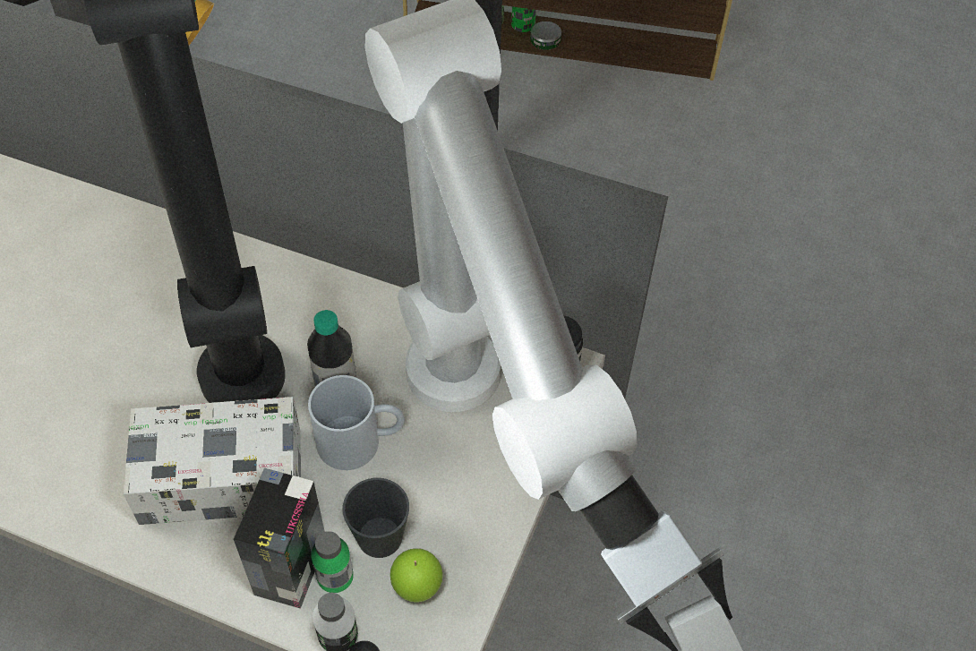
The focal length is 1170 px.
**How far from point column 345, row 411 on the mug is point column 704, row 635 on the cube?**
approximately 61.7 centimeters

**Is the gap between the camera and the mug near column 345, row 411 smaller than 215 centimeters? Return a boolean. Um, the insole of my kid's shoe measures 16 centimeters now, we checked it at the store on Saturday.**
true

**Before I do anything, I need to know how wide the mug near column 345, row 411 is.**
approximately 11.5 centimeters

